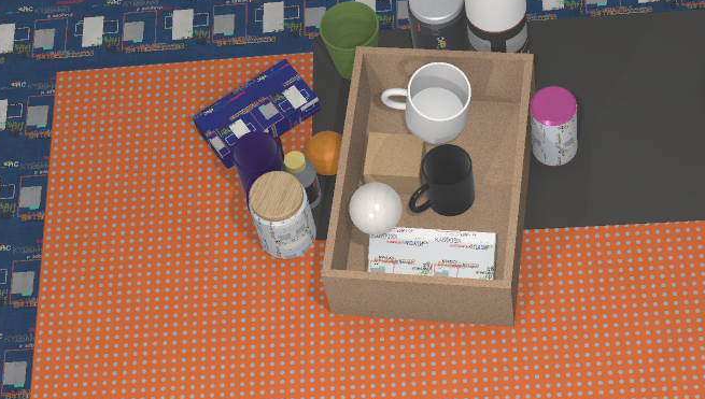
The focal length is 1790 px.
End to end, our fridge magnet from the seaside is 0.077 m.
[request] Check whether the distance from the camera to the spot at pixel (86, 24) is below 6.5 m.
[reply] yes
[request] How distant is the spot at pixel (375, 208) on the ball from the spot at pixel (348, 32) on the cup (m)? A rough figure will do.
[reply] 0.4 m
